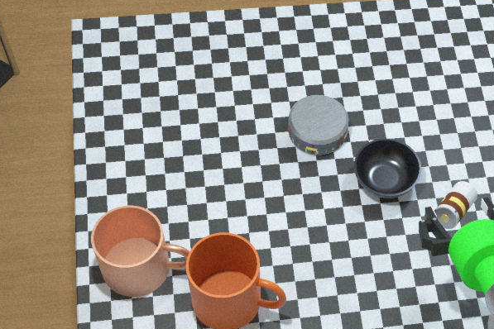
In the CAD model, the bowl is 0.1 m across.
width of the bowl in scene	0.1 m
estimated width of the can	0.09 m
